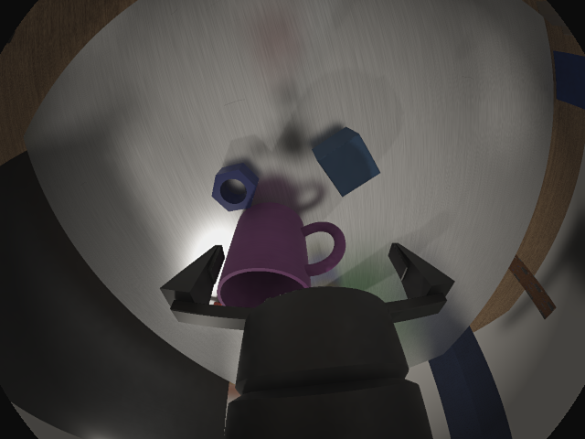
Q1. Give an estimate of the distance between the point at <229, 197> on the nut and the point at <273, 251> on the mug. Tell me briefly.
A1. 0.079 meters or so.

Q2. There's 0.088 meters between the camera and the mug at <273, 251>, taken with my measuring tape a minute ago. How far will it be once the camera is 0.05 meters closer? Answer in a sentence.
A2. That would be 0.038 meters.

